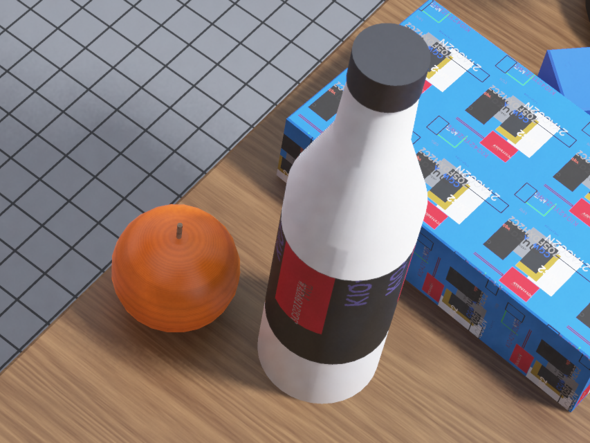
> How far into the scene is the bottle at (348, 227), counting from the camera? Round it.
69 cm.
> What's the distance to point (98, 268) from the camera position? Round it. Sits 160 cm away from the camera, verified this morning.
160 cm.
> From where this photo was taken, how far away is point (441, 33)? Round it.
90 cm.
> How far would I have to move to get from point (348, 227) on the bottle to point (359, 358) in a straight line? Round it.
11 cm.
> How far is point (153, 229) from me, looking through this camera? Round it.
81 cm.
